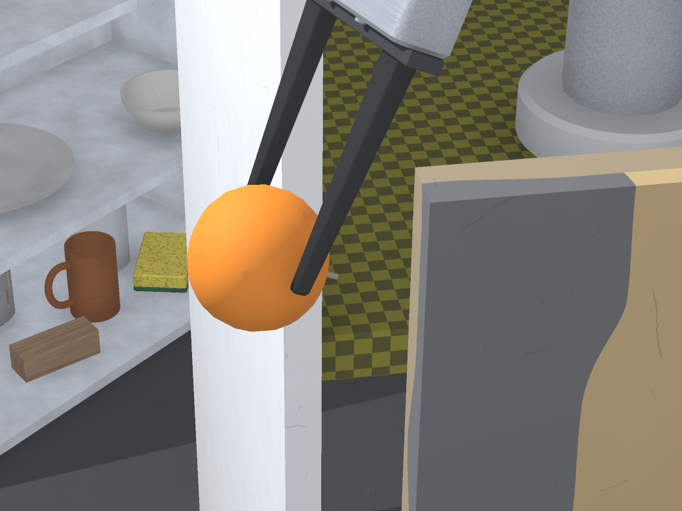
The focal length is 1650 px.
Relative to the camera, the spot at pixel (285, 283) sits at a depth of 26 inches.
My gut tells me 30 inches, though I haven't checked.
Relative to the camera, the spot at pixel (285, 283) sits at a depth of 26 inches.
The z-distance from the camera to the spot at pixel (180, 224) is 94 inches.
